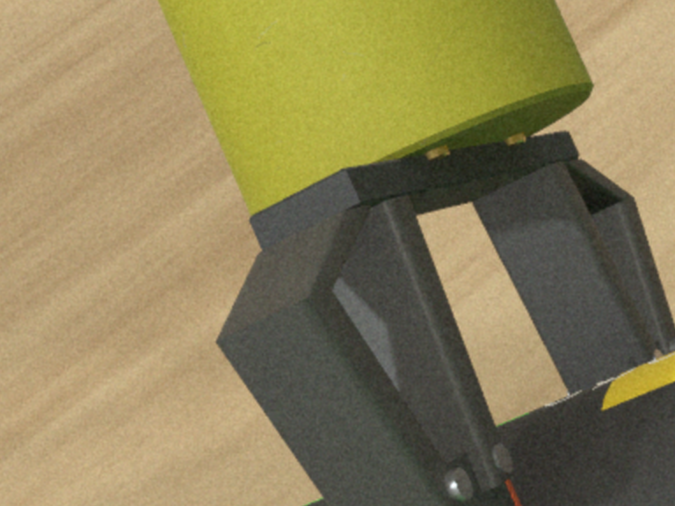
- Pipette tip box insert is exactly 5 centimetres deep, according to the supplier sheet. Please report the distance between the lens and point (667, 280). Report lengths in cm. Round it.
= 43
